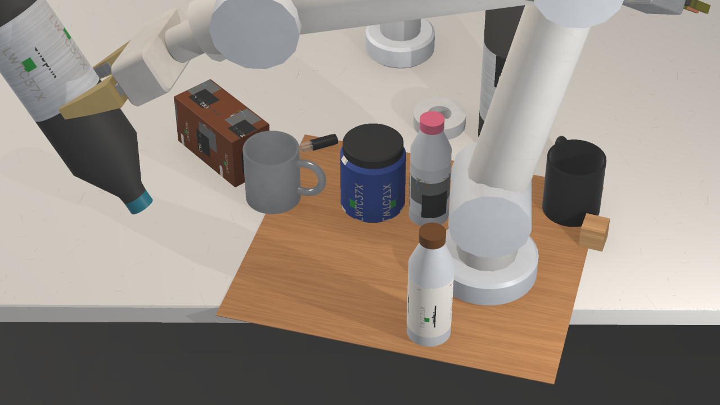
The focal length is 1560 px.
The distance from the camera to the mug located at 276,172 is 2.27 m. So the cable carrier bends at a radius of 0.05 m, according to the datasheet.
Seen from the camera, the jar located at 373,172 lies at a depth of 2.24 m.
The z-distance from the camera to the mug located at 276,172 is 2.27 m.
